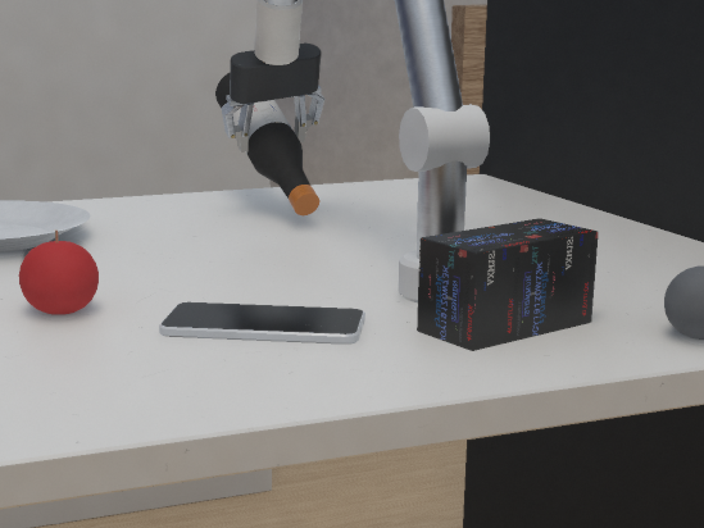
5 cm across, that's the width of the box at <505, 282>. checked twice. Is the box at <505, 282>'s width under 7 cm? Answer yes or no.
Yes.
